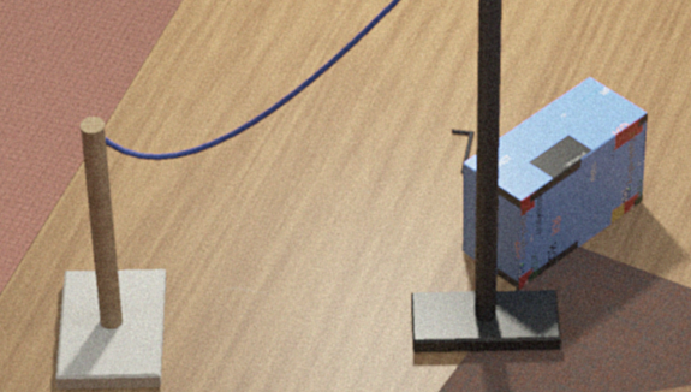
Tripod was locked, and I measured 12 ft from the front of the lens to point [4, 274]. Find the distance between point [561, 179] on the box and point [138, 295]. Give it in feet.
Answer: ~1.1 ft
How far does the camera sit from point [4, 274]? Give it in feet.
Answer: 12 ft
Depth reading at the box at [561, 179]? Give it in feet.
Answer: ~7.9 ft
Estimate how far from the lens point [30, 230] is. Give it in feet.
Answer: ~12.2 ft
